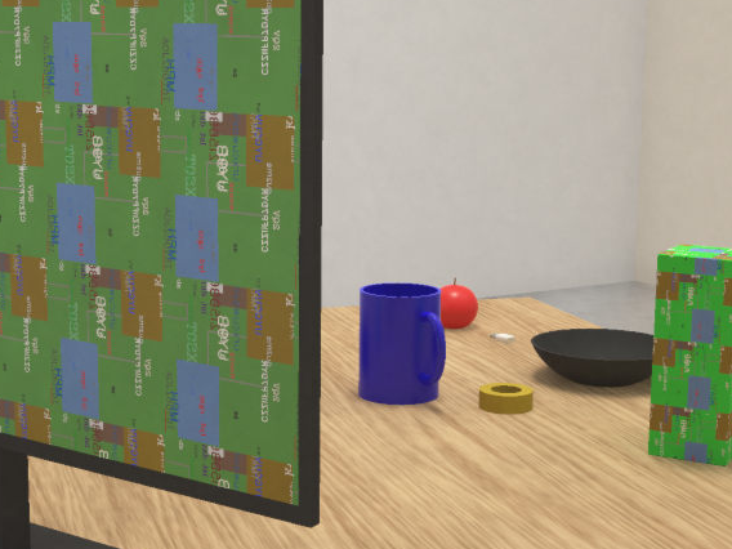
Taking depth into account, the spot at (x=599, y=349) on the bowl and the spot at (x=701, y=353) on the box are 38.2 cm apart.
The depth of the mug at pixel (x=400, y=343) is 144 cm.
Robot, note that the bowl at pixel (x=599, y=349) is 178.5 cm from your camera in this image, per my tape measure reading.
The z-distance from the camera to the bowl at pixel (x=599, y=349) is 178.5 cm.
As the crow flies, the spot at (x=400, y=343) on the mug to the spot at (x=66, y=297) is 65.9 cm.
